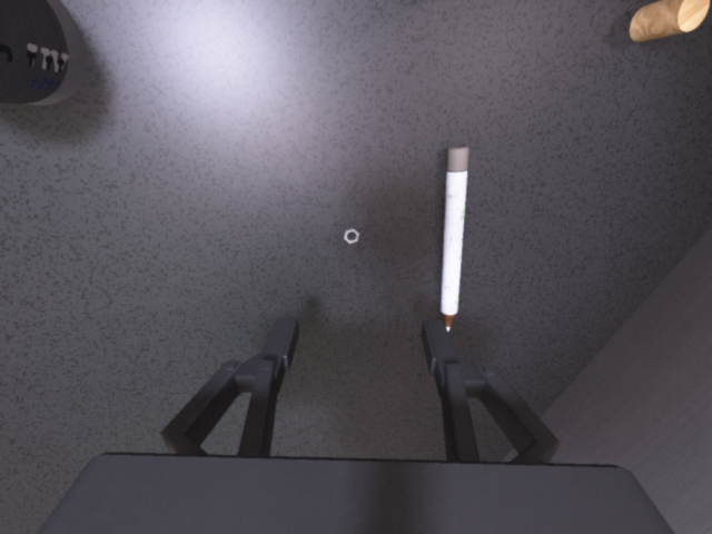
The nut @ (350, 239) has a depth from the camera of 22.2 cm.
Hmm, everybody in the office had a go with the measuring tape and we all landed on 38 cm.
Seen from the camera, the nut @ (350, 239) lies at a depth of 38 cm.
